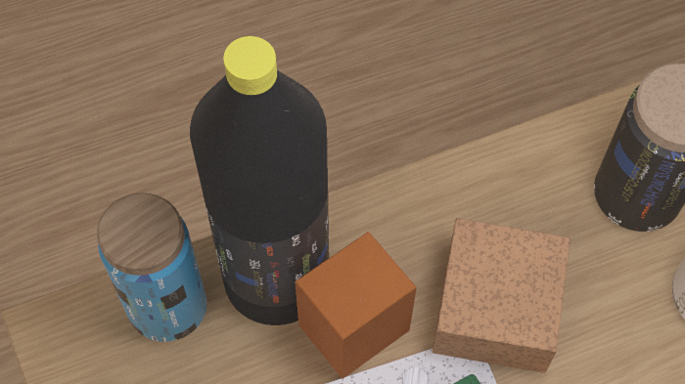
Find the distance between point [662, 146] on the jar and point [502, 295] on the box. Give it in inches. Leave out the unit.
7
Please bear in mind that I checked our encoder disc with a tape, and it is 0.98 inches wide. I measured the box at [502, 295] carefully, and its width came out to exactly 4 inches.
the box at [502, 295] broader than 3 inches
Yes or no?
yes
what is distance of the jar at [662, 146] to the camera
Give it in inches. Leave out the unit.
36
